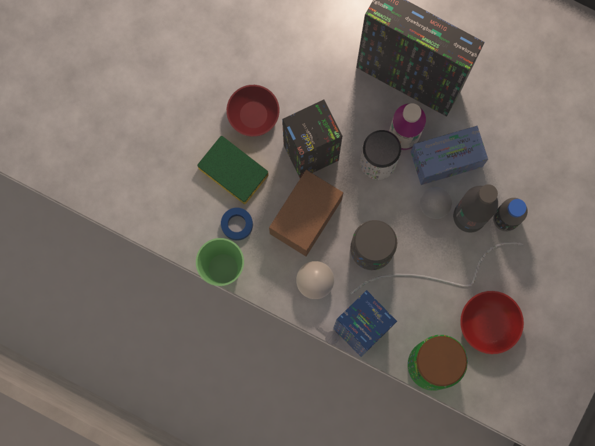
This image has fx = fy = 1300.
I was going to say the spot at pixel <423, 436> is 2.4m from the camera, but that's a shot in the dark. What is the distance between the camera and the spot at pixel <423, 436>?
The camera is 2.9m from the spot at pixel <423, 436>.

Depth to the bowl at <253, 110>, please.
Roughly 2.4m from the viewpoint.

